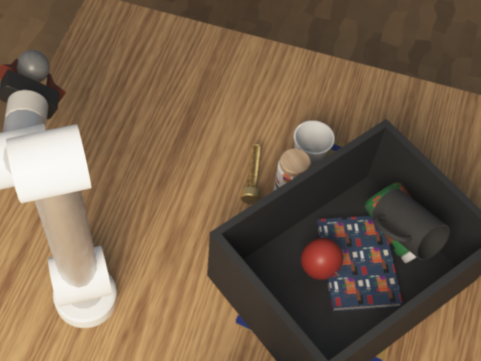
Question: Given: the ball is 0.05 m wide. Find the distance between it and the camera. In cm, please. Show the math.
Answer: Physical size = 5.0 cm (from the question)
Edge pixels: (18, 57), (49, 71)
Apparent size = √((49 − 18)² + (71 − 57)²) = 34 px
Focal length ≈ 790 px
Distance from the camera = focal length × physical size / apparent size = 790 × 5.0 / 34 = 116.2 cm
